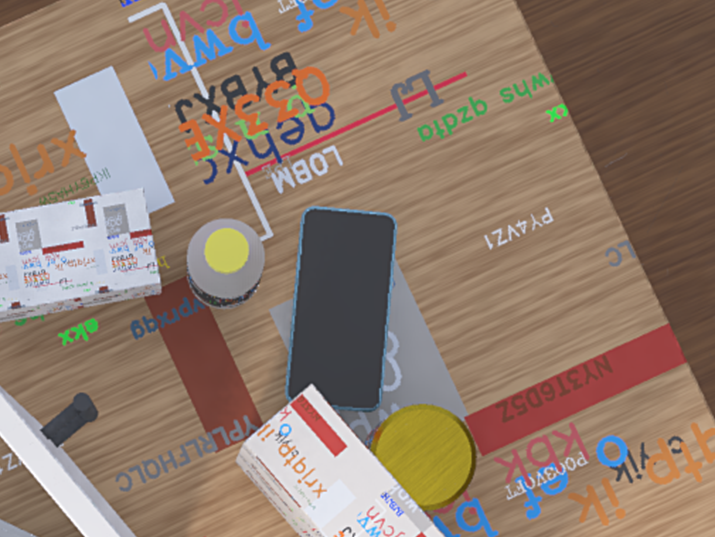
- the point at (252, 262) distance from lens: 6.1 ft.
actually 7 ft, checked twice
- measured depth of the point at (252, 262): 7 ft.
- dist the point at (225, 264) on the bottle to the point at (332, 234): 0.6 ft.
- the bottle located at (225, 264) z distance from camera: 6.9 ft.
